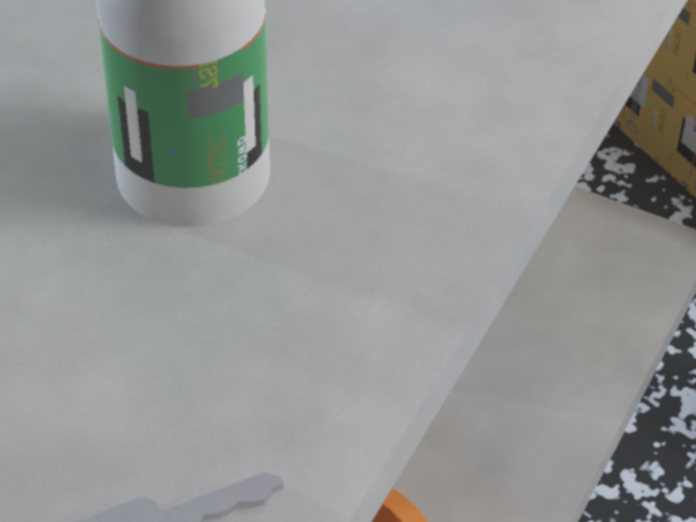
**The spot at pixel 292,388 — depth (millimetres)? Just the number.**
462

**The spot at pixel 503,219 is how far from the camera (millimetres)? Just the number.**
503

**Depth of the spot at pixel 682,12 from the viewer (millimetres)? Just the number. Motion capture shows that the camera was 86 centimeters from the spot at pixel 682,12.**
860

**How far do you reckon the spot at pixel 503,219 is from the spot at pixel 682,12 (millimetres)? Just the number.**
388

